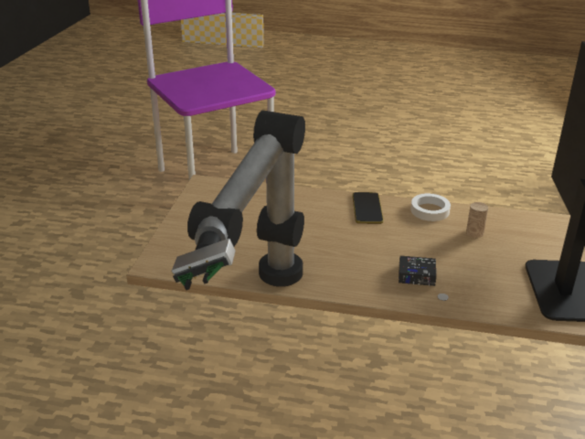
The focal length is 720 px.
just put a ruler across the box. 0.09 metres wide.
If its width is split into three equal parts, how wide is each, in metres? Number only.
0.03
